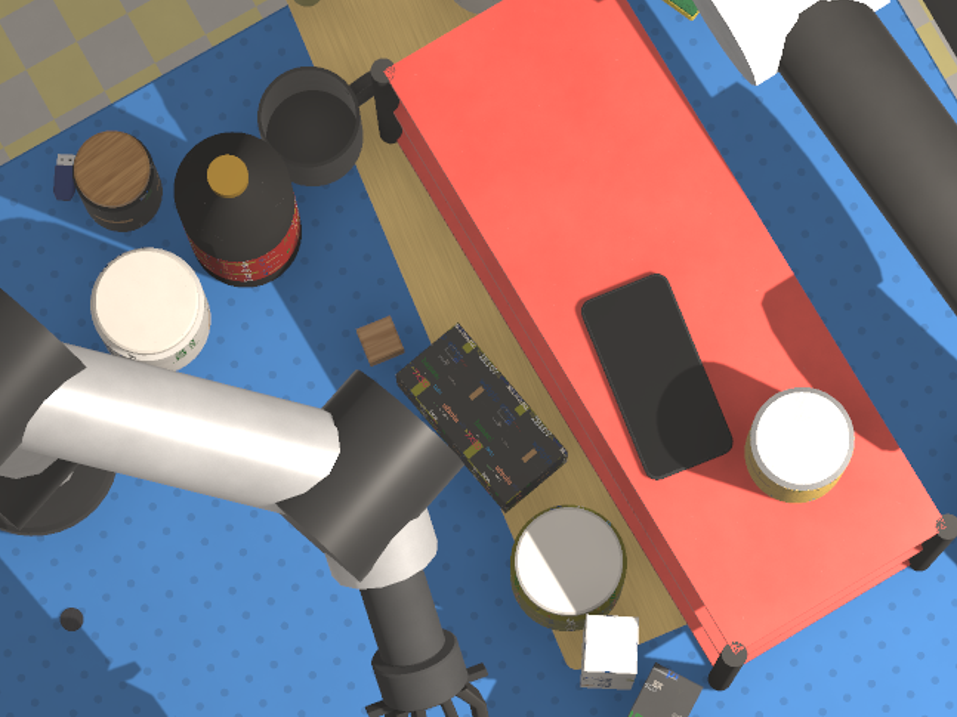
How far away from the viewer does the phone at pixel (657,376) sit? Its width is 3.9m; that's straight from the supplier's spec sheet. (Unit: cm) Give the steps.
3.9m can't be right, so I'll go by the picture.
True span ~ 6.7 cm
Edges: (614, 393), (699, 359)
Span in pixels = sqrt((699 - 614)**2 + (393 - 359)**2) = 92 px
Focal length ~ 5890 px
Distance = focal length * true span / span in pixels = 5890 * 6.7 / 92 = 428.9 cm
